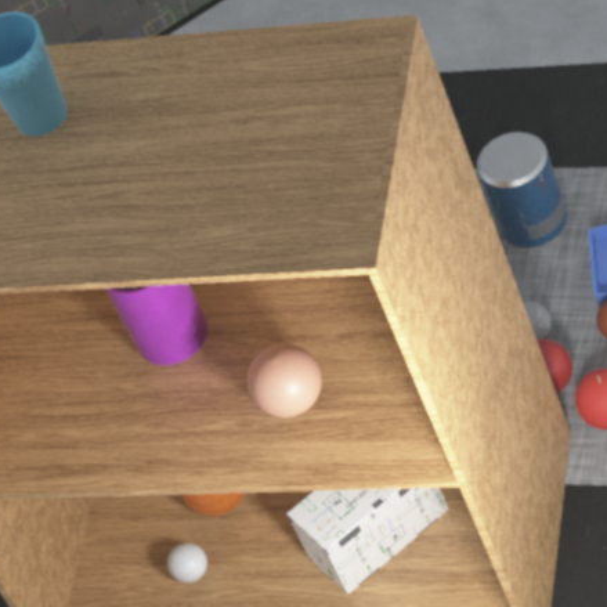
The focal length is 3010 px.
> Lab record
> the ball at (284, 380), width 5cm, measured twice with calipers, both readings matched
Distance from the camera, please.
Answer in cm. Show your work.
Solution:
Actual size ≈ 5.0 cm (from the question)
Endpoints: (258, 406), (310, 354)
Apparent size = sqrt((310 - 258)^2 + (406 - 354)^2) = 74 px
Distance = focal length * actual size / apparent size = 3010 * 5.0 / 74 = 203.4 cm
